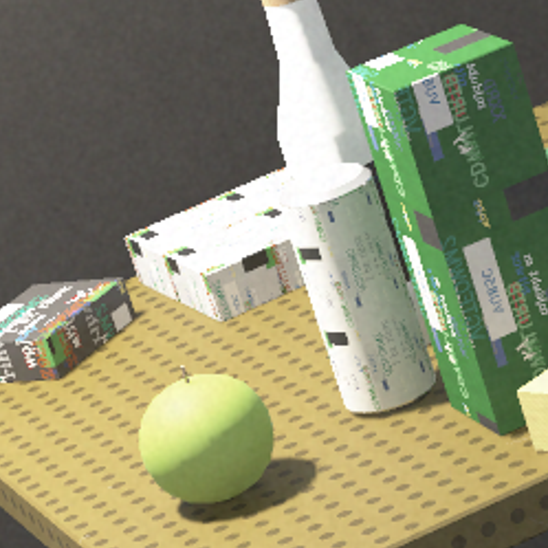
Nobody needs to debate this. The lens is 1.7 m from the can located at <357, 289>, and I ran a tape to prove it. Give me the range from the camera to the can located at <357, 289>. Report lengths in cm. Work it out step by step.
Distance from the camera = 170.0 cm (as stated)
Answer: 170.0 cm
